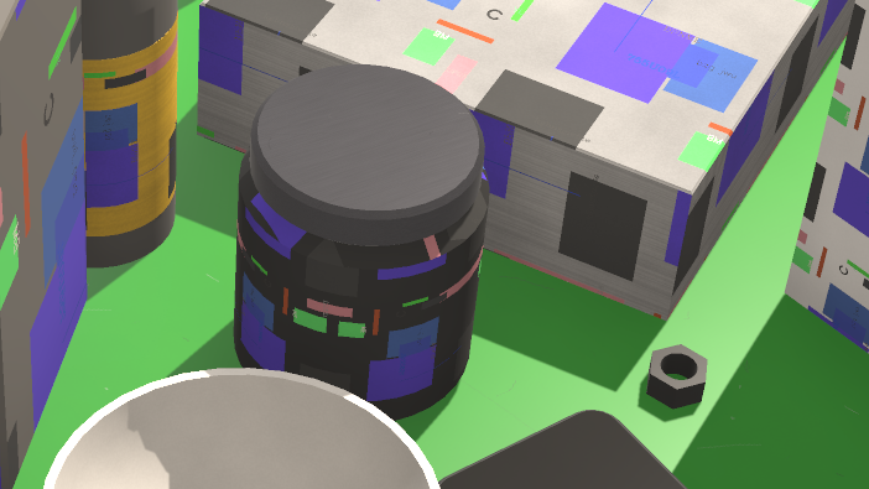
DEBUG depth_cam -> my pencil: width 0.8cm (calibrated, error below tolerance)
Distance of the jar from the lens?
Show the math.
Real span ≈ 7.9 cm
Endpoints: (238, 224), (482, 254)
Span in the image = sqrt((482 - 238)^2 + (254 - 224)^2) = 246 px
Focal length ≈ 2690 px
Depth = focal length * real span / span in the image = 2690 * 7.9 / 246 = 86.4 cm
